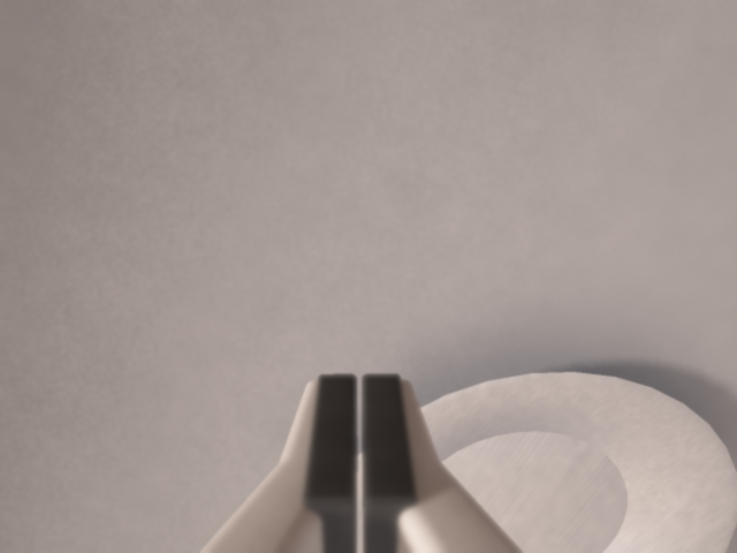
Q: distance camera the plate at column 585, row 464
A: 19.2 centimetres.
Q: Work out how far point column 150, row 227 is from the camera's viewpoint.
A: 15.4 centimetres.
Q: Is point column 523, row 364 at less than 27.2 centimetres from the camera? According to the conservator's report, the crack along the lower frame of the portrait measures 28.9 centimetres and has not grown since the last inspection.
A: Yes.
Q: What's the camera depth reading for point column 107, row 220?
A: 15.3 centimetres.
